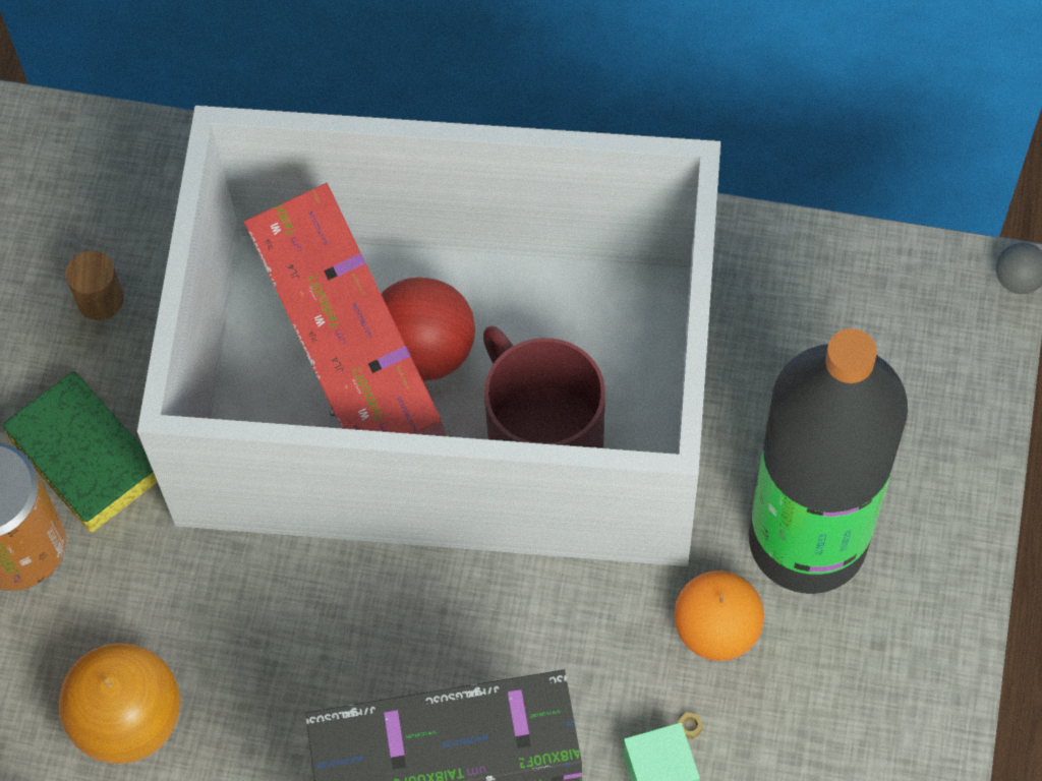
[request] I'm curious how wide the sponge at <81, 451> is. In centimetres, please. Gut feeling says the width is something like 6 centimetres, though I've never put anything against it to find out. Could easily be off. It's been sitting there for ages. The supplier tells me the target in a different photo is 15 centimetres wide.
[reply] Approximately 7 cm.
